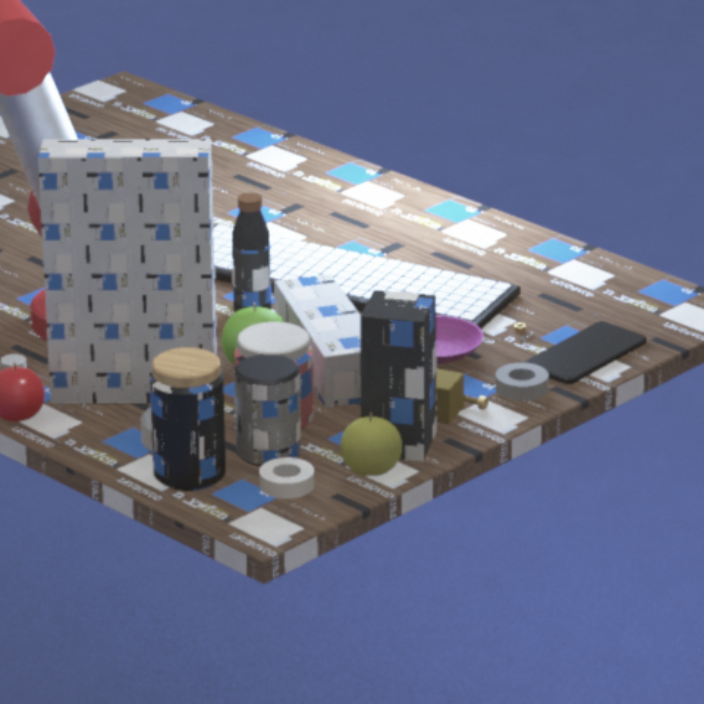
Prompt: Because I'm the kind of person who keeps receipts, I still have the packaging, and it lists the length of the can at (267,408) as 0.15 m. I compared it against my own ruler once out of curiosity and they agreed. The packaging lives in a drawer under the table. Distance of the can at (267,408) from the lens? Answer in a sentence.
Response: Measured from the camera, the can at (267,408) is 4.81 m away.

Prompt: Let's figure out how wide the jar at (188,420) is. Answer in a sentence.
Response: The jar at (188,420) has a width of 0.1 m.

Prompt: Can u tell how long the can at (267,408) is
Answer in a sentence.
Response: The true length of the can at (267,408), not its pixel size, is 0.15 m.

